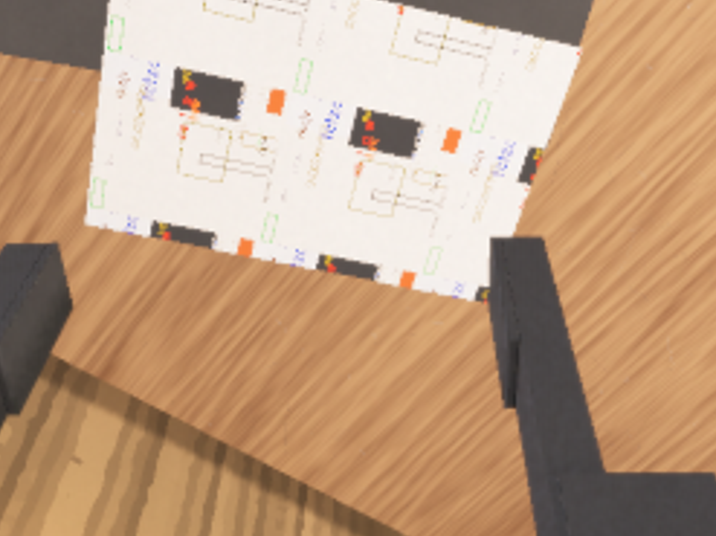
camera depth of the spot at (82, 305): 685 millimeters
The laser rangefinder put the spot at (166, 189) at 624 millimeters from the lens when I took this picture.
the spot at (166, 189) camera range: 624 millimeters
